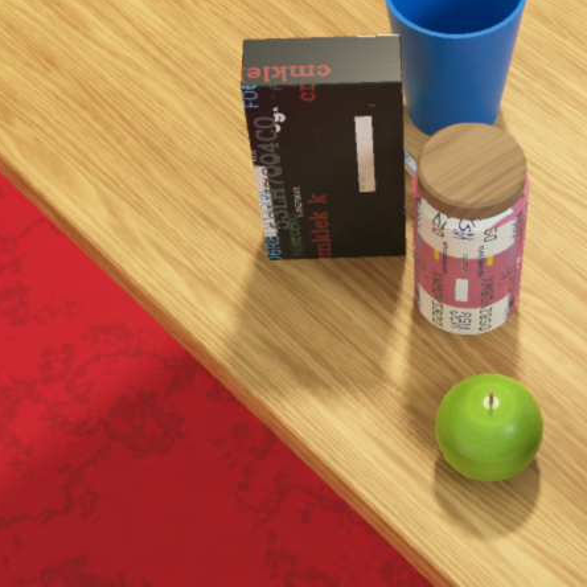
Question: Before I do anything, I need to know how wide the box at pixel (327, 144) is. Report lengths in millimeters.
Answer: 86

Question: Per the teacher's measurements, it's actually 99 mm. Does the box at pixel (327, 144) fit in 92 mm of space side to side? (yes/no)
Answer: no

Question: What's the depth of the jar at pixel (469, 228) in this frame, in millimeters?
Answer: 873

